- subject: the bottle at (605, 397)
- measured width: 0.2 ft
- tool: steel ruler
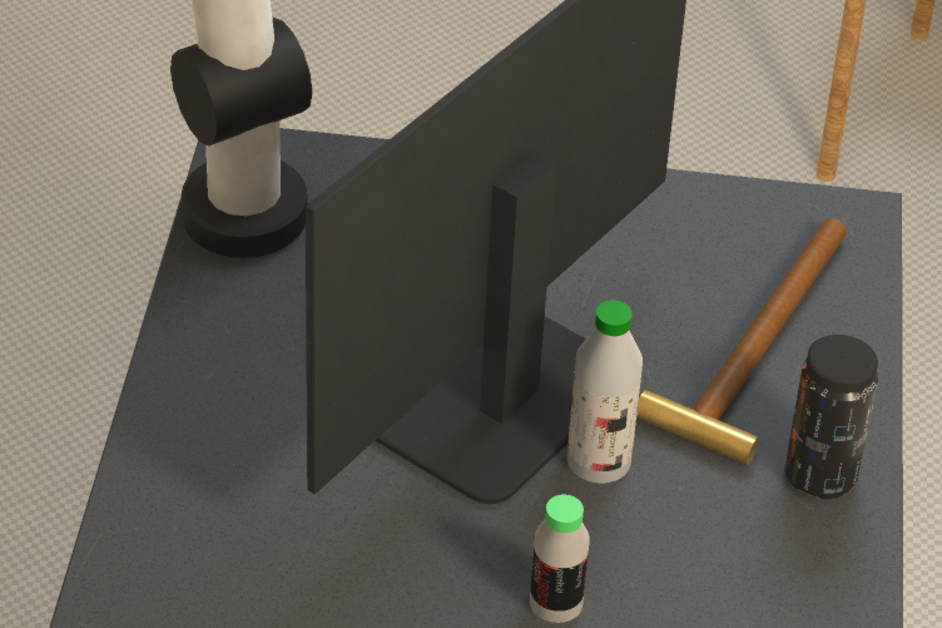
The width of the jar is 0.2 ft.
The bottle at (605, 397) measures 0.2 ft across.
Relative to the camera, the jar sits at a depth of 8.1 ft.
